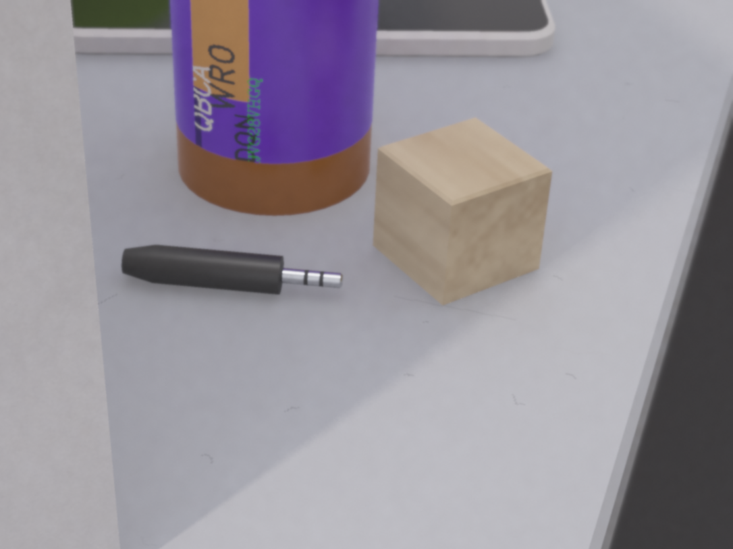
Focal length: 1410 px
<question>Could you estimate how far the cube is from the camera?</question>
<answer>12 in</answer>
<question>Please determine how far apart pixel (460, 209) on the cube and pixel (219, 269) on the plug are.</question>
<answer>2.2 in</answer>
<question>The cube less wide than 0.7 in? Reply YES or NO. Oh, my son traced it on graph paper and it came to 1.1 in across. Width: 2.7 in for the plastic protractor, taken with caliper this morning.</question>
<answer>NO</answer>
